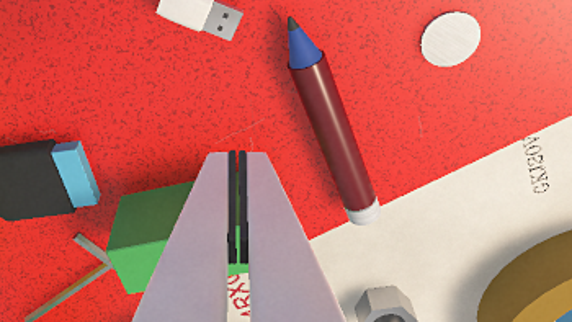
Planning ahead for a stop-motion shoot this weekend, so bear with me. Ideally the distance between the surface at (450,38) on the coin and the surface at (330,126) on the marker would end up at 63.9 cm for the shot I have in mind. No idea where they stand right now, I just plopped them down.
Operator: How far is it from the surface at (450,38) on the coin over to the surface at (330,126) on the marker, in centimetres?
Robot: 5.6 cm
